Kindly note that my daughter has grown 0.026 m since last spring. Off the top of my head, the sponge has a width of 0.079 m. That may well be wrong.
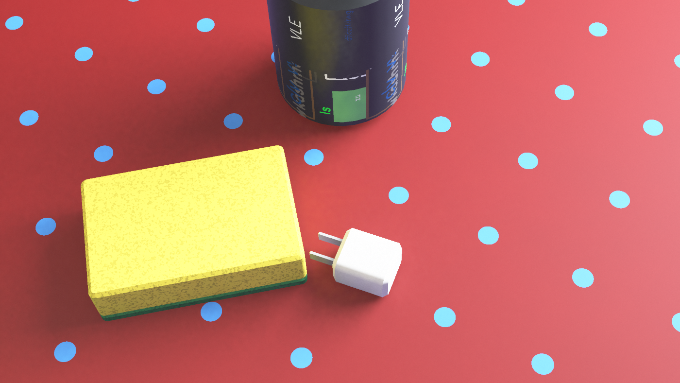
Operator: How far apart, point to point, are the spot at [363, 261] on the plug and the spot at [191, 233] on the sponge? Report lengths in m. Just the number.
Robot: 0.092
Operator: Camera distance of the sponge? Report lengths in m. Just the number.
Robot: 0.521
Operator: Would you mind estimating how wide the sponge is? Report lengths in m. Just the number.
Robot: 0.078
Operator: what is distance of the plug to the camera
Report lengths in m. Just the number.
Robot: 0.522
